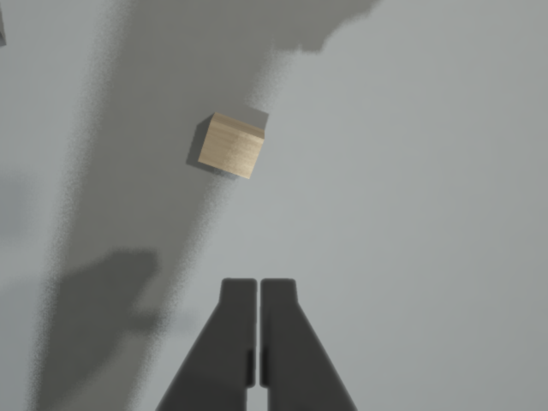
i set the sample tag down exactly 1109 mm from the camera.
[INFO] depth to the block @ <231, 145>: 201 mm
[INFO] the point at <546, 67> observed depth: 203 mm
